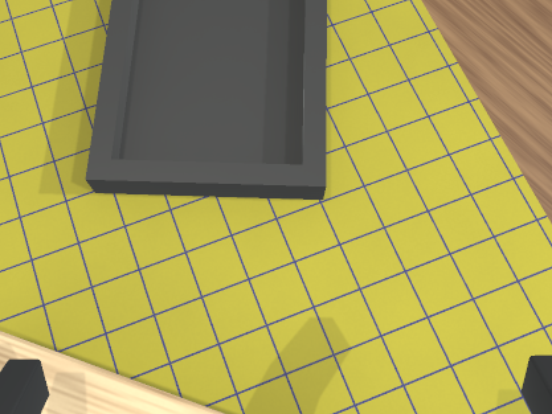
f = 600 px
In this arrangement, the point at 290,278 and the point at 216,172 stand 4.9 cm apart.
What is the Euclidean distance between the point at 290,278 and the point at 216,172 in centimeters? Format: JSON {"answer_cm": 4.9}
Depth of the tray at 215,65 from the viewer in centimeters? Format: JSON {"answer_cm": 25.4}
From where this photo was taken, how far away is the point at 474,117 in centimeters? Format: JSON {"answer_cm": 25}
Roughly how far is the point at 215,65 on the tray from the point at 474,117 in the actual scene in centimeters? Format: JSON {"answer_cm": 11.1}
